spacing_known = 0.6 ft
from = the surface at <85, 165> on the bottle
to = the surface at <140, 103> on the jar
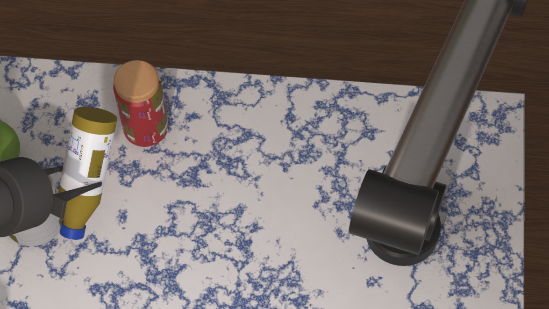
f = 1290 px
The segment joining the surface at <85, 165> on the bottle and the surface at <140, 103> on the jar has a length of 0.6 ft.
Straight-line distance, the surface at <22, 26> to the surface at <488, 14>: 3.7 ft.
